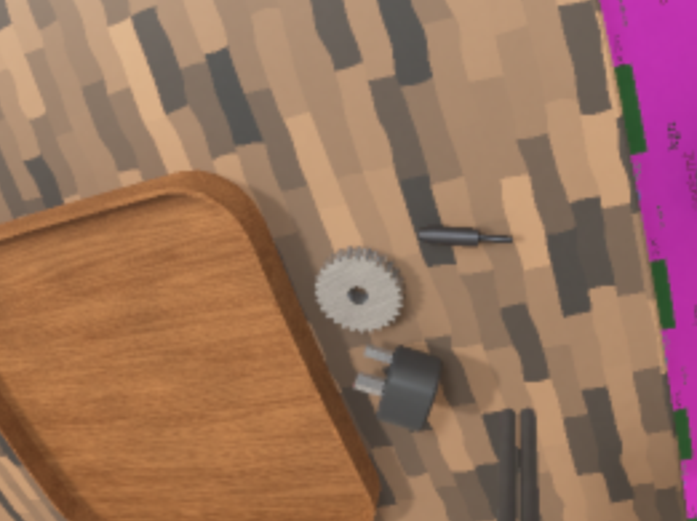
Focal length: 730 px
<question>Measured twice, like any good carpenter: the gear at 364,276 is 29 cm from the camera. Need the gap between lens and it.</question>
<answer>It's 29 cm, as stated.</answer>
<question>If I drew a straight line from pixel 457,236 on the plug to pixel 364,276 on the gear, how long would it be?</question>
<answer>Straight line: 4.2 cm.</answer>
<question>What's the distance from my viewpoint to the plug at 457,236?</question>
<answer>27.3 cm.</answer>
